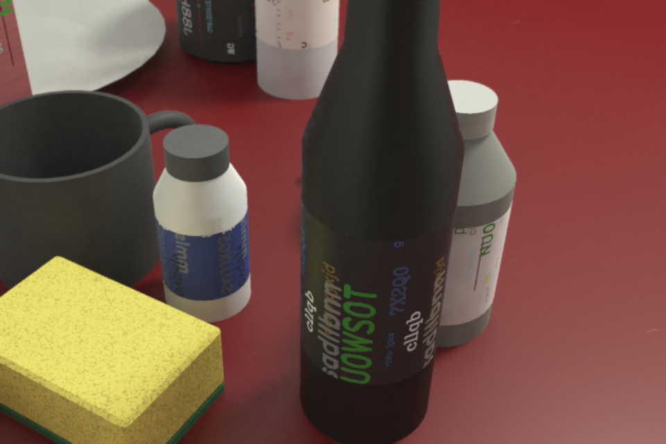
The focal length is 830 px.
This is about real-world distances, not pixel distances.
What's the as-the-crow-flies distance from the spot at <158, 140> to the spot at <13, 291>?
approximately 8.1 inches
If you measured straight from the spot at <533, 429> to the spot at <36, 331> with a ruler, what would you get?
approximately 8.8 inches
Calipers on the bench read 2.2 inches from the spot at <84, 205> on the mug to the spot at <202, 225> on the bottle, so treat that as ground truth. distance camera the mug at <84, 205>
approximately 14.5 inches
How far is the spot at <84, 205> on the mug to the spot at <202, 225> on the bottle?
2.2 inches
